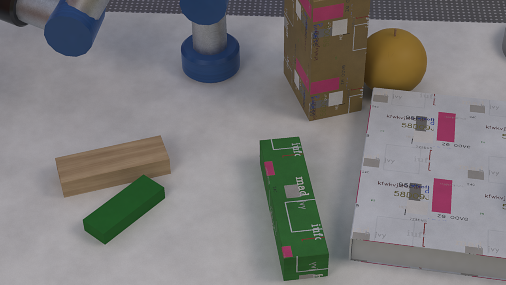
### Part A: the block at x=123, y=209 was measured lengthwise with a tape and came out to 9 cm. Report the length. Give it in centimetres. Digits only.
9

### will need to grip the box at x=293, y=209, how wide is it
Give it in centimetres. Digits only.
4.7

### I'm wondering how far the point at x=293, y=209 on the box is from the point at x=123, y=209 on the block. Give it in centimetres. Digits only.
17.7

